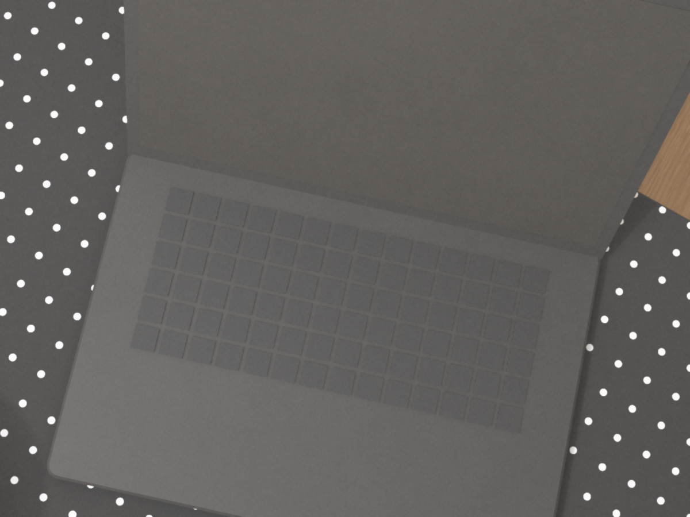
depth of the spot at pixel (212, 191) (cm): 65.3
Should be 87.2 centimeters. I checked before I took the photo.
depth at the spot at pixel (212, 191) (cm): 87.2
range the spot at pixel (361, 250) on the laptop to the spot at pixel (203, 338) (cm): 16.1
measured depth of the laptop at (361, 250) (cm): 86.7
